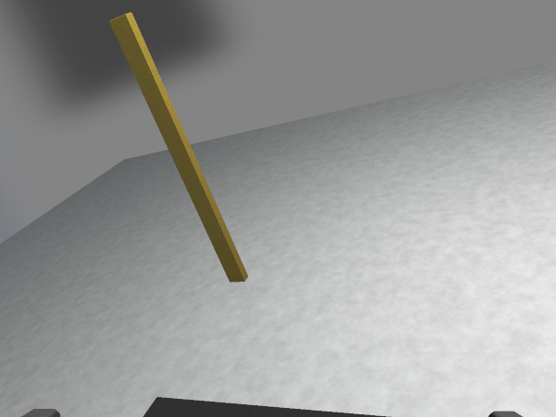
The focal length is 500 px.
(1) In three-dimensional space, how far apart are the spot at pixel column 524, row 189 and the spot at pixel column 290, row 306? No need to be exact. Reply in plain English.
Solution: The distance is about 1.3 meters.
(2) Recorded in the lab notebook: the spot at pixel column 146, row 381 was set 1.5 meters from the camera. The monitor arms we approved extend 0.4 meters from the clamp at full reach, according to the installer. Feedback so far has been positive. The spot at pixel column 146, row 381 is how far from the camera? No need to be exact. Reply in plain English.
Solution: It's 1.5 meters, as stated.
